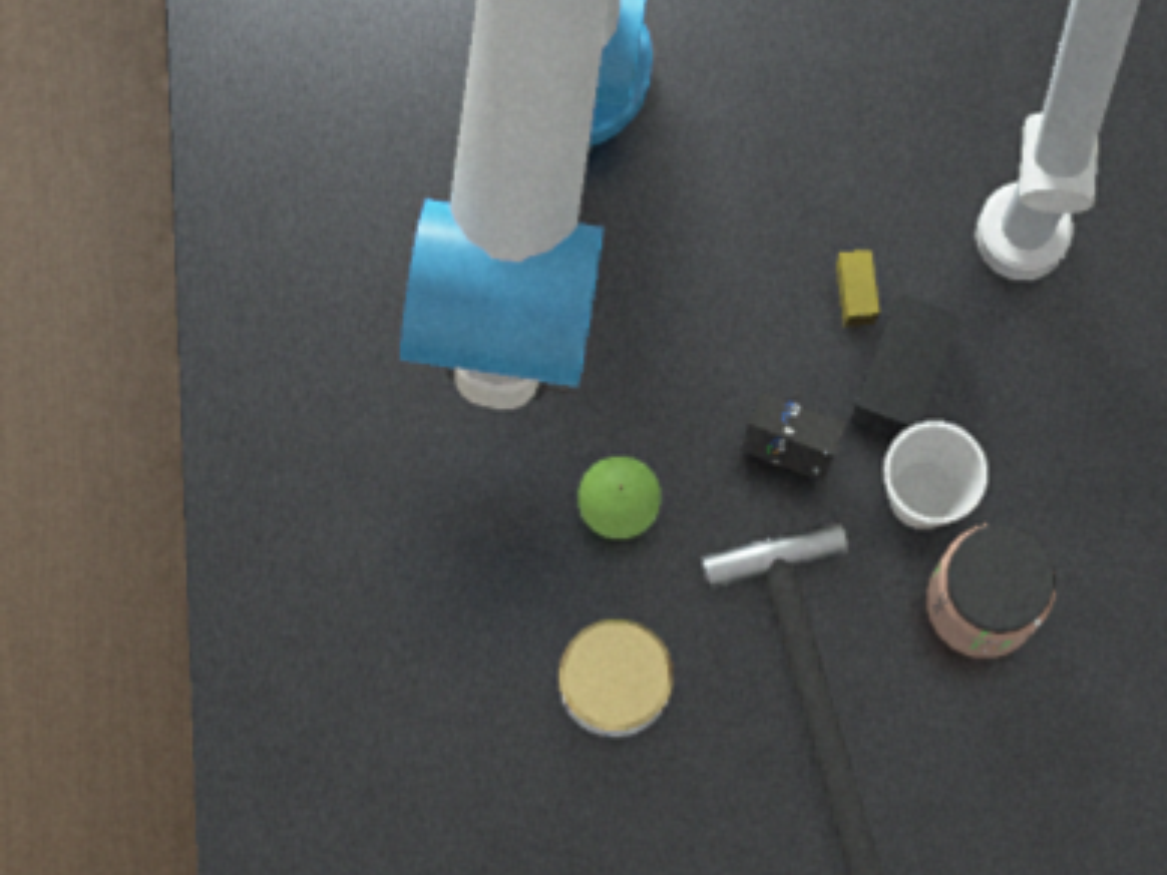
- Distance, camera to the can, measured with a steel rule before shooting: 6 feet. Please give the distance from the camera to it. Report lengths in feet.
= 6
